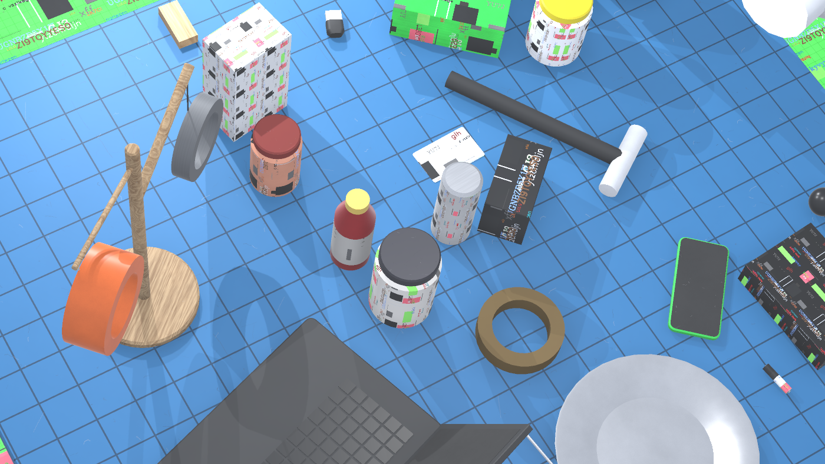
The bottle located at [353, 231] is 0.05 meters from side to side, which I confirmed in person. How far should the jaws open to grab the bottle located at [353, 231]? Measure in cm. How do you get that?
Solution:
True span = 5.0 cm (from the question)
No estimate is needed, so the answer is 5.0 cm.
